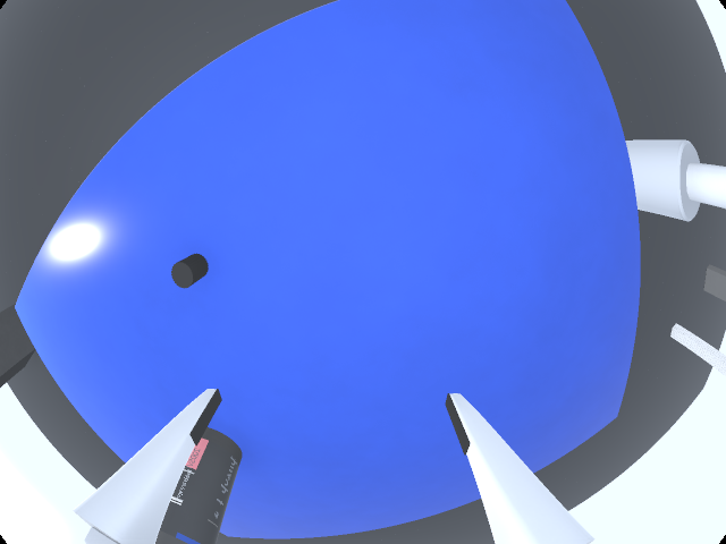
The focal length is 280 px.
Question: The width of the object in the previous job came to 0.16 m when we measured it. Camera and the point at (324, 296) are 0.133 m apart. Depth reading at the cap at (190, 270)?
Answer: Depth: 0.109 m.

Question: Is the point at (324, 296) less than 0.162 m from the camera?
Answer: Yes.

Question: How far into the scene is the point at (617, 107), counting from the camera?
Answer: 0.534 m from the camera.

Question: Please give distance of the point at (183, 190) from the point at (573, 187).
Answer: Straight line: 0.207 m.

